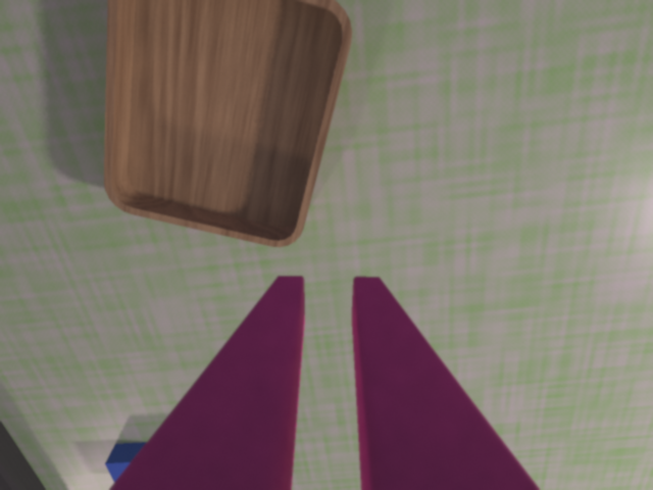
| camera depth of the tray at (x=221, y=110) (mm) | 175 |
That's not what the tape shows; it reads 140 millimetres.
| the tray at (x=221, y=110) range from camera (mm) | 140 |
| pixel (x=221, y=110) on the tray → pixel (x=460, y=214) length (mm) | 93 |
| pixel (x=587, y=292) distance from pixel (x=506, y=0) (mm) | 116 |
